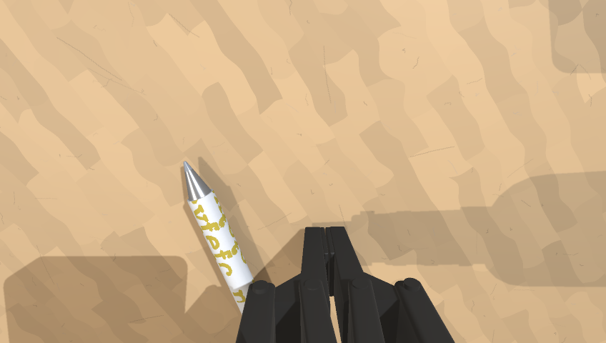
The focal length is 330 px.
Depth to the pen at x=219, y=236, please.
Roughly 13.2 centimeters.
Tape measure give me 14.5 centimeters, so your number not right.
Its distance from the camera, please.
14.5 centimeters.
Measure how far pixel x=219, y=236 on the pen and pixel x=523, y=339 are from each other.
Roughly 16.6 centimeters.
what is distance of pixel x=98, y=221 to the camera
Roughly 15.7 centimeters.
